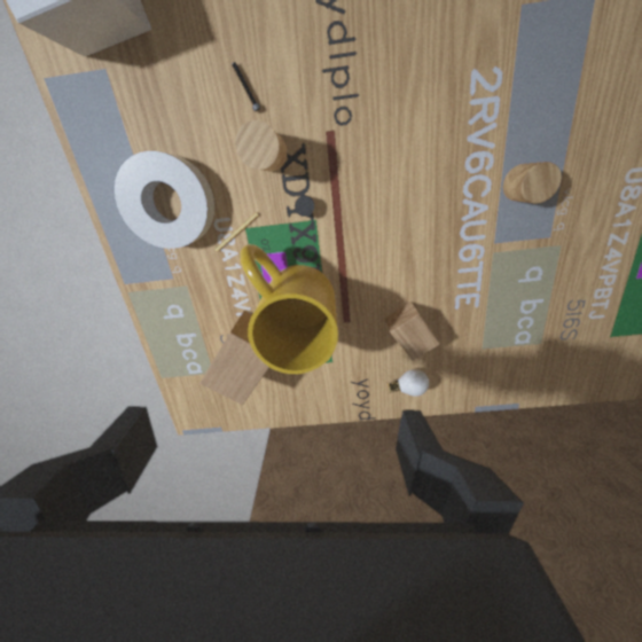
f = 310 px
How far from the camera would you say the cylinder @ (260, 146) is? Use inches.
7.9
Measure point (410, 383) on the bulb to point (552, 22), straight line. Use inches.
11.4
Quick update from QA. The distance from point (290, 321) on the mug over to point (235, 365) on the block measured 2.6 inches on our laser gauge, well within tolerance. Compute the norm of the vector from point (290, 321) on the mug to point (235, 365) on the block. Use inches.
2.6
